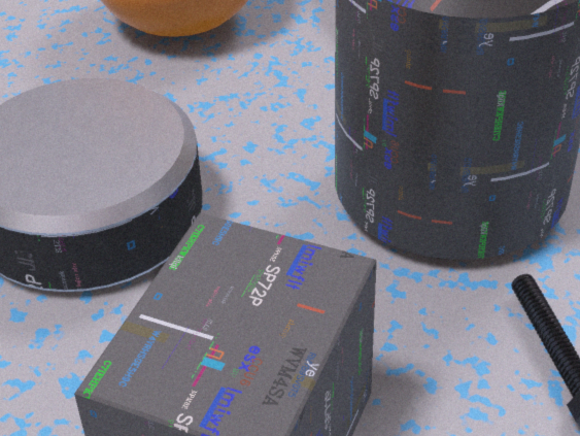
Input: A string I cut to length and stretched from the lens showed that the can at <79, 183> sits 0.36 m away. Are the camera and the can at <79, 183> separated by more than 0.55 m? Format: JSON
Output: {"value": false}
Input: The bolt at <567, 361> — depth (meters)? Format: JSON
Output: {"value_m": 0.332}
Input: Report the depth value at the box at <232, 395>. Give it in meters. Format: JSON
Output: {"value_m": 0.261}
